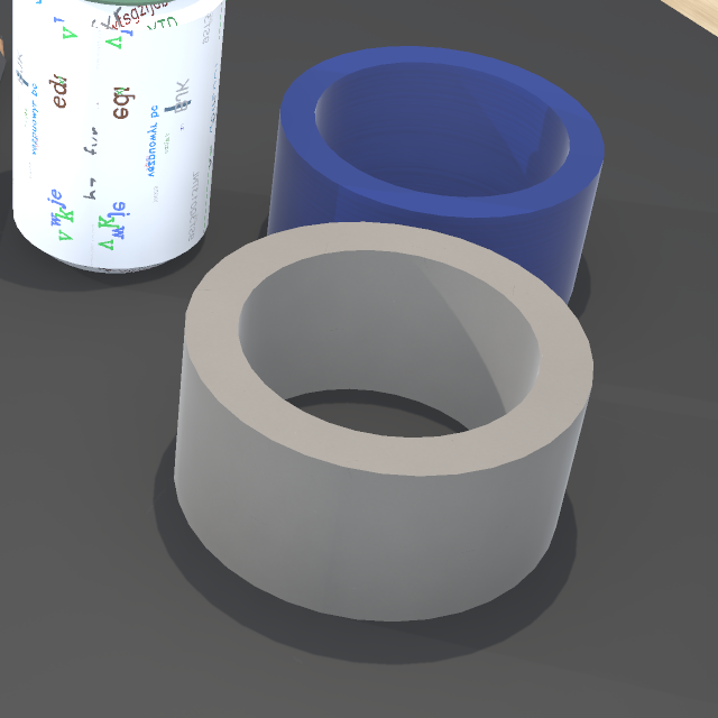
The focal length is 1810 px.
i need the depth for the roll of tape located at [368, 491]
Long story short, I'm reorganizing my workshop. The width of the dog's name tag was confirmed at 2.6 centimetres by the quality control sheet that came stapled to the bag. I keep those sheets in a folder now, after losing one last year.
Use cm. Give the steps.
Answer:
True span ≈ 9.8 cm
Edges: (180, 407), (578, 436)
Span in pixels = √((578 - 180)² + (436 - 407)²) = 399 px
Distance from the camera = focal length × true span / span in pixels = 1810 × 9.8 / 399 = 44.5 cm
